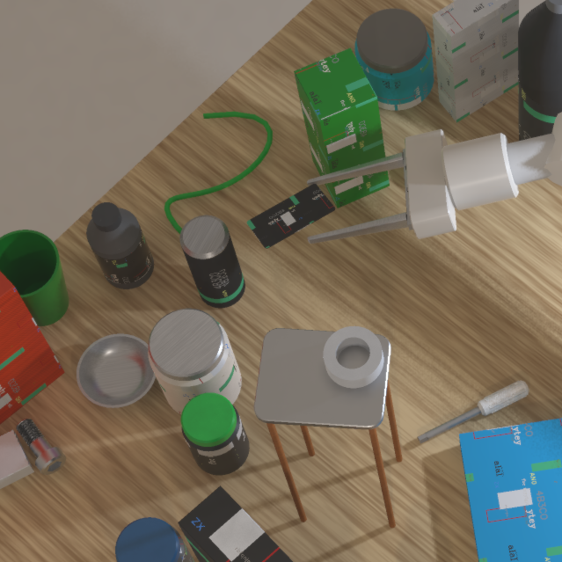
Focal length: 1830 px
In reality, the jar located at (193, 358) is 8 cm wide.
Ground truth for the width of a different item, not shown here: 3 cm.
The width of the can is 5 cm.
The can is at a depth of 197 cm.
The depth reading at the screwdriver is 201 cm.
